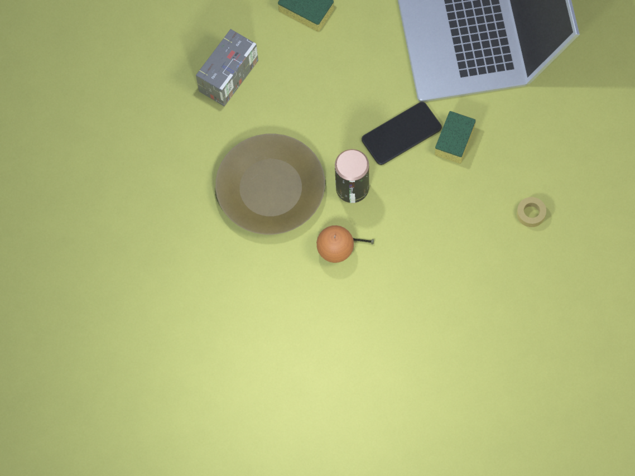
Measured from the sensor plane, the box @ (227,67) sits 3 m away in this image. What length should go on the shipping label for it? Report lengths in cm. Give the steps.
Depth ≈ 300.0 cm, as given
Edges: (206, 95), (248, 39)
Size in the image = √((248 - 206)² + (95 - 39)²) = 70 px
Focal length ≈ 1780 px
Real size = depth × size in the image / focal length = 300.0 × 70 / 1780 = 11.8 cm
